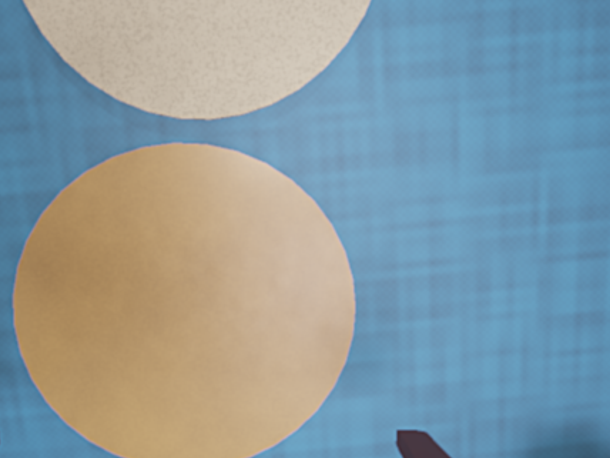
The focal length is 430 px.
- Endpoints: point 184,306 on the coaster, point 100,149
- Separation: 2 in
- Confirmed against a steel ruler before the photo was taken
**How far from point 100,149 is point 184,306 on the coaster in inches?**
2 in

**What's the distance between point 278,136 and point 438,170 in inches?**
2 in

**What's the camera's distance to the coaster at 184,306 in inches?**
5 in

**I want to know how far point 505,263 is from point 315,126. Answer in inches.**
3 in

